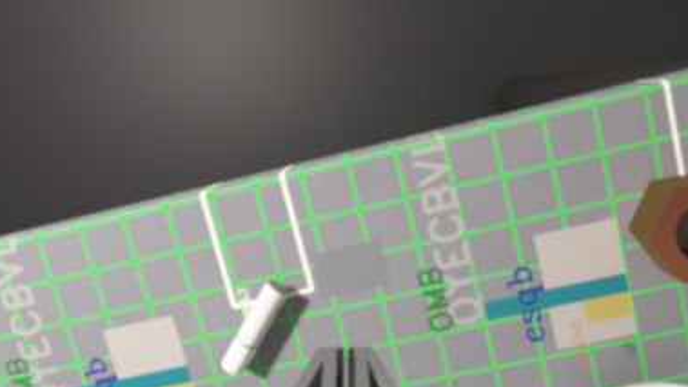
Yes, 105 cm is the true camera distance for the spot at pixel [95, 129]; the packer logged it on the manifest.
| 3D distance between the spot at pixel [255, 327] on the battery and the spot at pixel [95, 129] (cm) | 95 |
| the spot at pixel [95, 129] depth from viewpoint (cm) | 105 |
